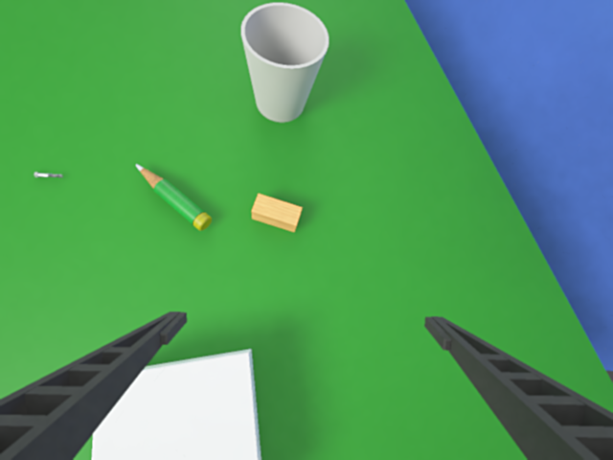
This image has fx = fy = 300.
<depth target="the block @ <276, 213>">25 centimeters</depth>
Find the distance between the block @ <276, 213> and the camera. 25 centimeters
